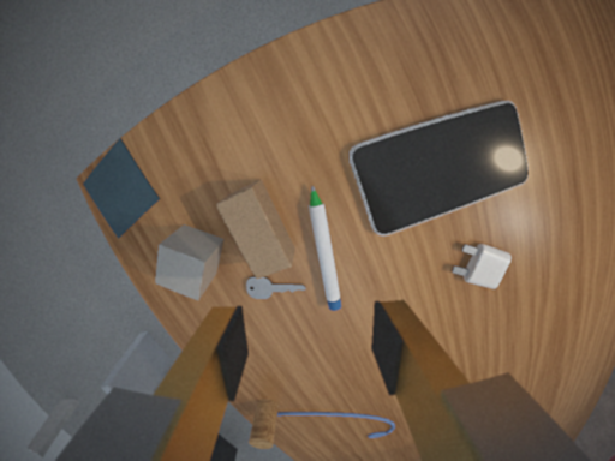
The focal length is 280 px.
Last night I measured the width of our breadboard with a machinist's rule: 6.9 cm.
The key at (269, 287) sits 25.1 cm from the camera.
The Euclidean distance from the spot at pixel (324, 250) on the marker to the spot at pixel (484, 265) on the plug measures 15 cm.
